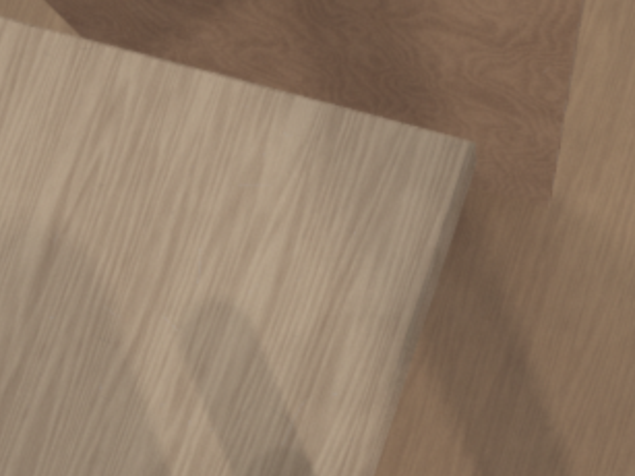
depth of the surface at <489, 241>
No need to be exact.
Roughly 109 cm
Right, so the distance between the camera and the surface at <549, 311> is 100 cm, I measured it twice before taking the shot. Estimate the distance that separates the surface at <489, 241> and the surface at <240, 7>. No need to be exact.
Roughly 43 cm
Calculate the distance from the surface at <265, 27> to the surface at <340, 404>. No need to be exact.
Roughly 54 cm
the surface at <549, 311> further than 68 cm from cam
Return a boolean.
True
